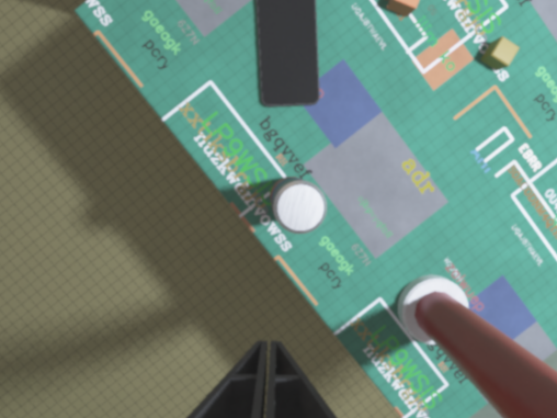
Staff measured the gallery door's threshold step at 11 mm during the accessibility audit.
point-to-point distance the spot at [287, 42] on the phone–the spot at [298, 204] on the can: 229 mm
